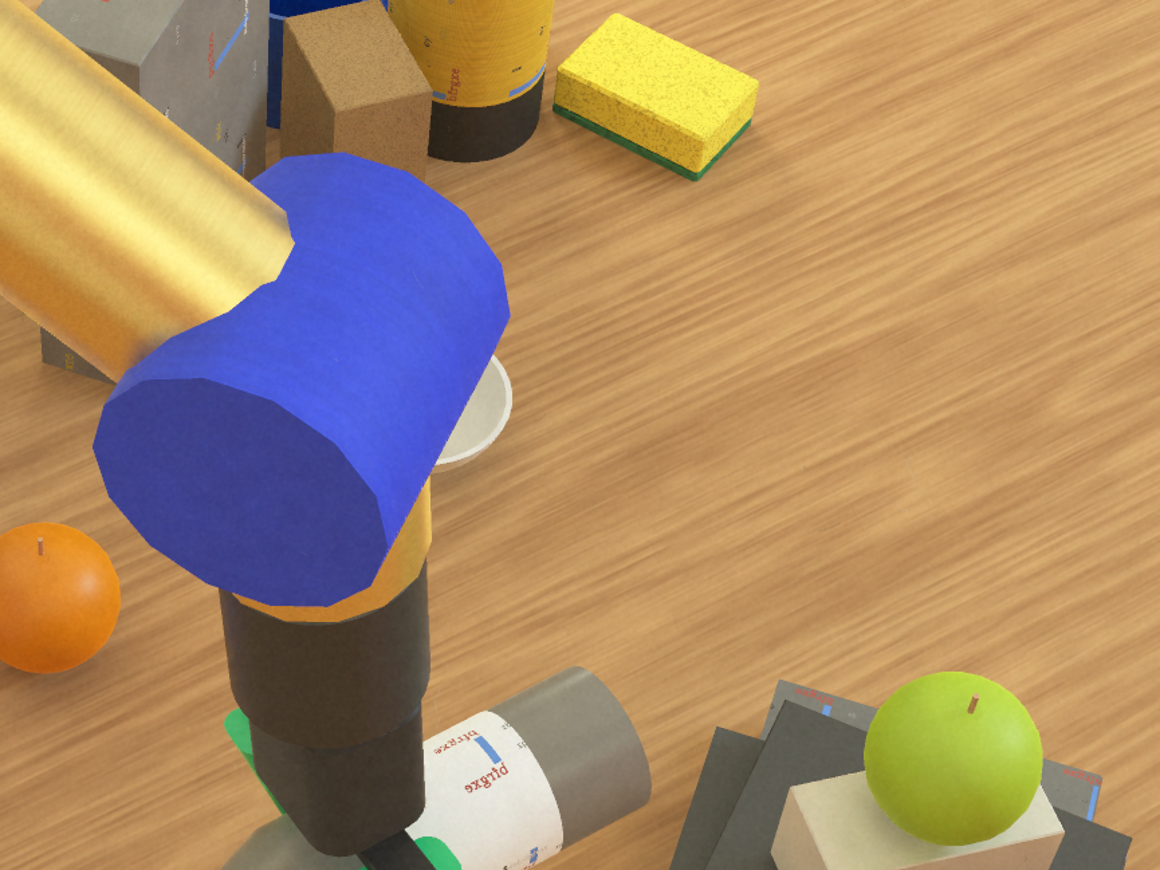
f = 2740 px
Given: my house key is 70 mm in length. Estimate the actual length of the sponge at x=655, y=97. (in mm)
101 mm
